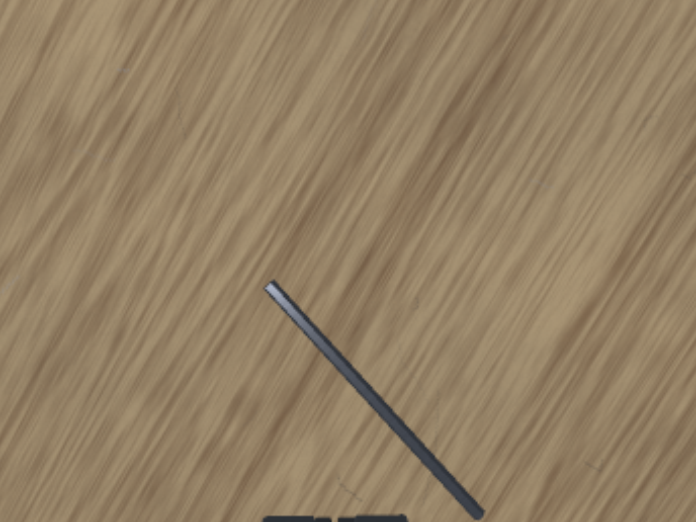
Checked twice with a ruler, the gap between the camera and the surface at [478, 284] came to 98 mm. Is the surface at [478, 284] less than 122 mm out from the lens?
Yes.

